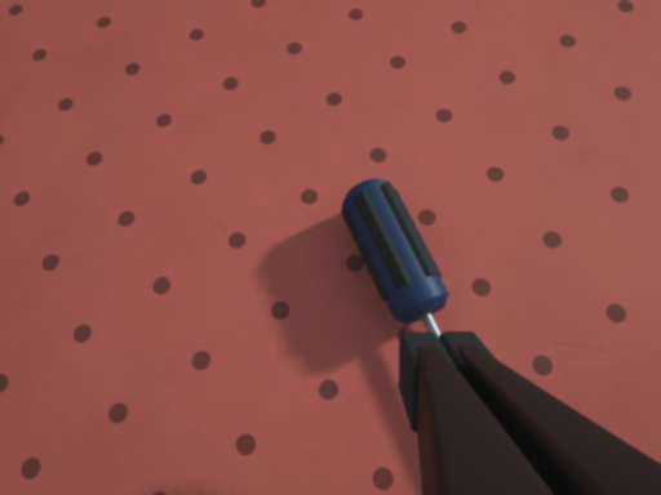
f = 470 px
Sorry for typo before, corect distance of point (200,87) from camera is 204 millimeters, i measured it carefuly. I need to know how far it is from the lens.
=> 204 millimeters
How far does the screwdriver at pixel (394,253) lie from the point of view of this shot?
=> ~152 millimeters
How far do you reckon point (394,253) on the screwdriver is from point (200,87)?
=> ~117 millimeters
